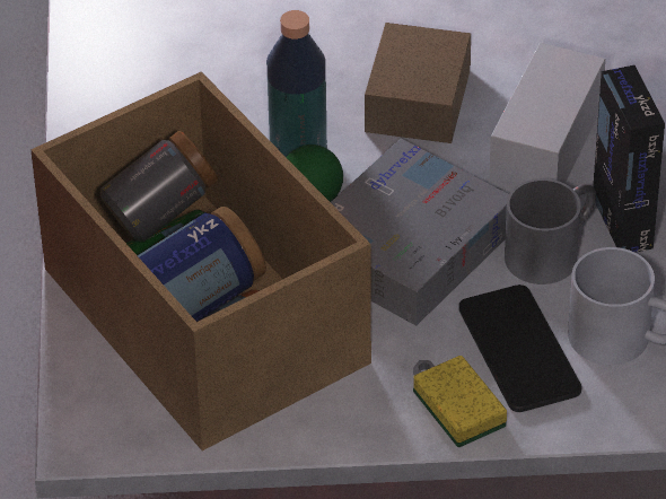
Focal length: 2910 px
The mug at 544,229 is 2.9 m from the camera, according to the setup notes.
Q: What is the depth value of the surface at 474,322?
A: 2.91 m
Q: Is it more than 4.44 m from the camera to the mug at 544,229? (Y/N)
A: N
